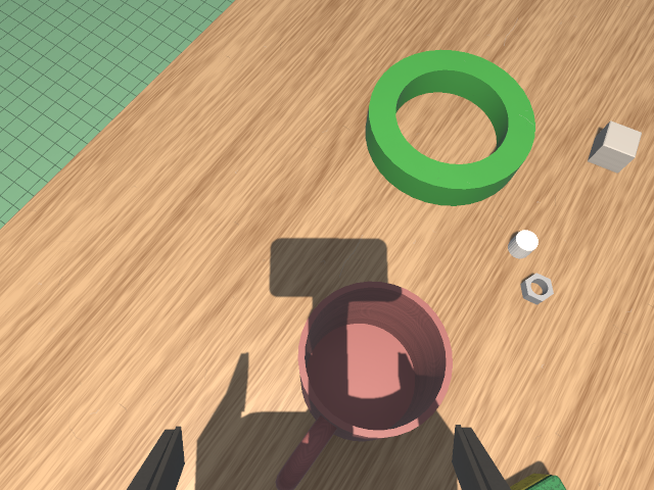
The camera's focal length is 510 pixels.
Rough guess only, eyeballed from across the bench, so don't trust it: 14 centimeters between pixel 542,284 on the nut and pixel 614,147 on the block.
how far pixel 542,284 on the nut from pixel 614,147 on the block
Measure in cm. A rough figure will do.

11

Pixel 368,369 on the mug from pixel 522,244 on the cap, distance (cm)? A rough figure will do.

12

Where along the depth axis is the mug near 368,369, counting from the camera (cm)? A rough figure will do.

30

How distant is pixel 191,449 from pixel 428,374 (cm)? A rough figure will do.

14

